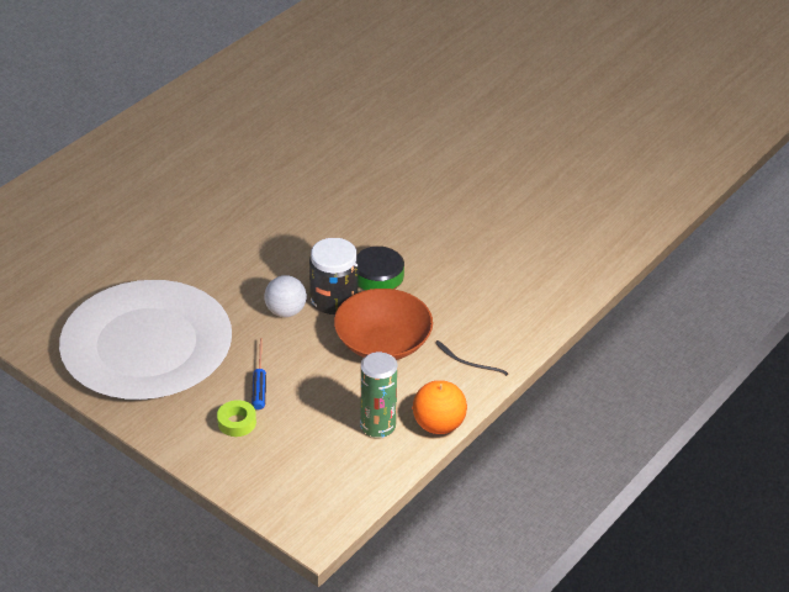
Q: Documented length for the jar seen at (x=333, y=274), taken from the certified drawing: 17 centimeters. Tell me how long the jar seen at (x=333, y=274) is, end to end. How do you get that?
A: True size ≈ 17.0 cm (given)
No estimate is needed, so the answer is 17.0 cm.
